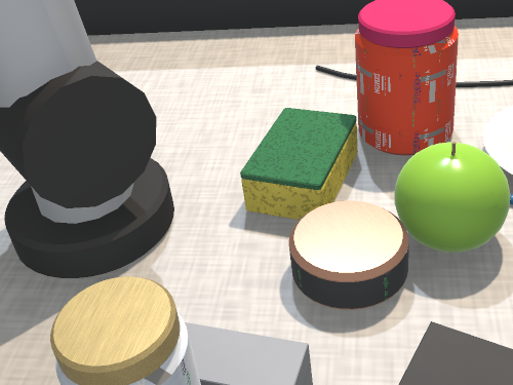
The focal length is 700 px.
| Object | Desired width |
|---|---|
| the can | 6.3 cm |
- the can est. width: 8 cm
